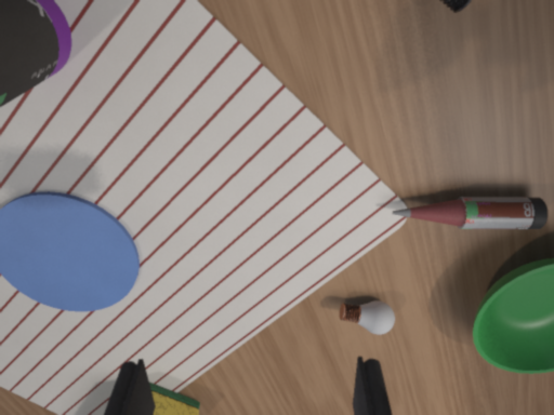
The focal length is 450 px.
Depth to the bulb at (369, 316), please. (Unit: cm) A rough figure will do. about 30 centimeters
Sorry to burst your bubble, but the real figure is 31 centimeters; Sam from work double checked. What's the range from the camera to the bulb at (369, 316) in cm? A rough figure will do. 31 centimeters
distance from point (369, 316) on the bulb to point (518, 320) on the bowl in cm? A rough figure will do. about 12 centimeters
